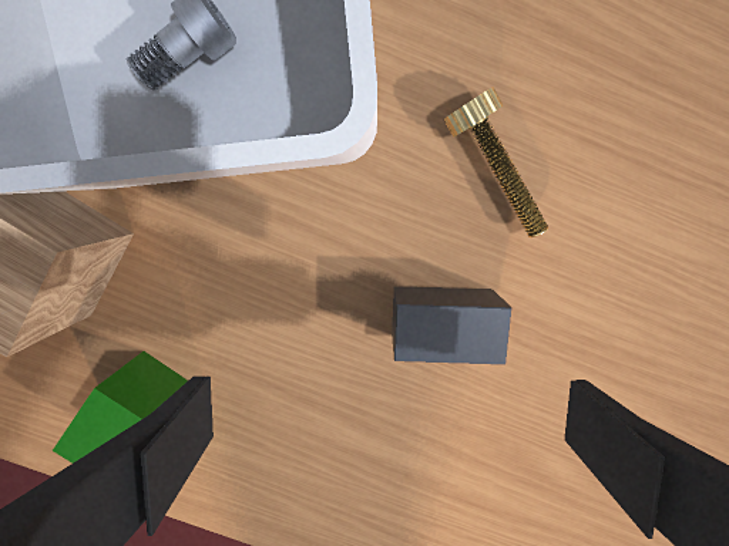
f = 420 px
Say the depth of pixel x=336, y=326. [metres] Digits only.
0.22
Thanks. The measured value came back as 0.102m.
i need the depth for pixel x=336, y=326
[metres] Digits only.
0.102
